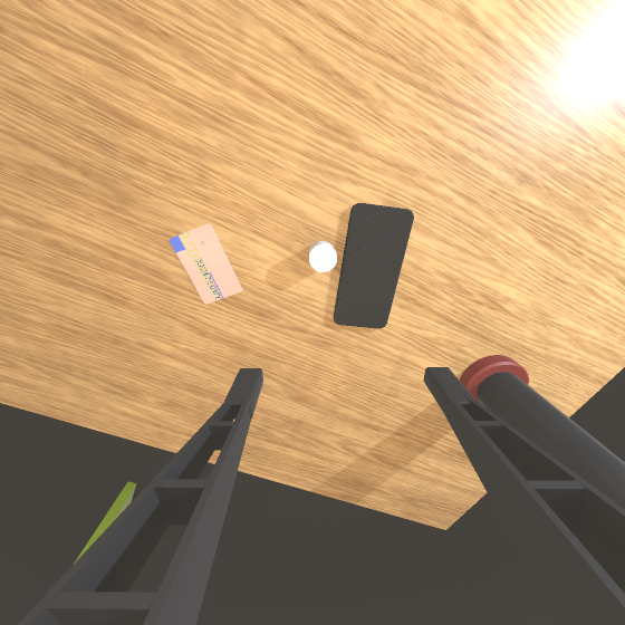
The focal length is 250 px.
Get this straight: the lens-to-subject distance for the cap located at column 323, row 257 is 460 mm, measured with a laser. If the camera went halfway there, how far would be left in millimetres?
230 mm.
